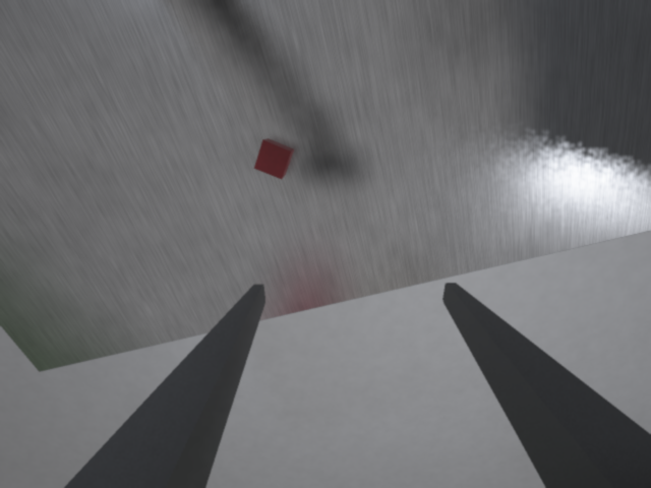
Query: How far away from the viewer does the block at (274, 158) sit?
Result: Roughly 26.5 centimetres.
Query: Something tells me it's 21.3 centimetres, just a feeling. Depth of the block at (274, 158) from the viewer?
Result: 26.5 centimetres or so.
